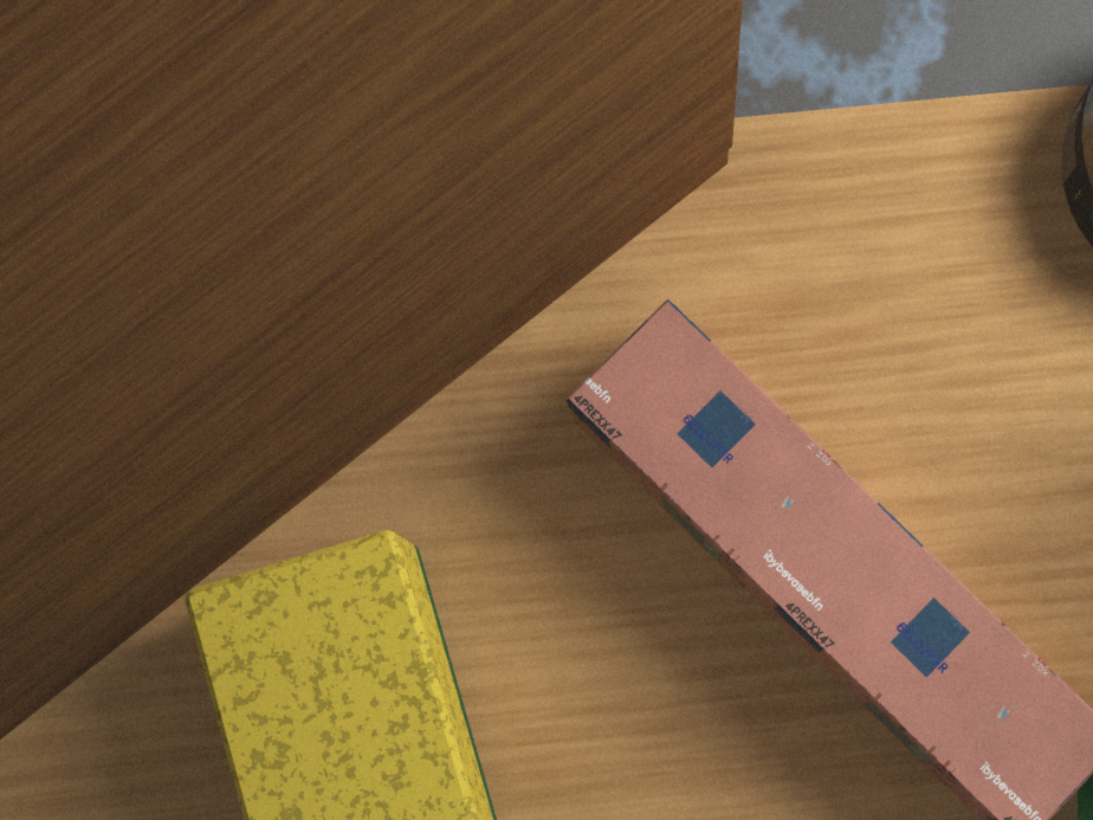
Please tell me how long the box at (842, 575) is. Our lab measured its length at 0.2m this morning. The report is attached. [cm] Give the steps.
Actual span = 20.0 cm (from the question)
No estimate is needed, so the answer is 20.0 cm.
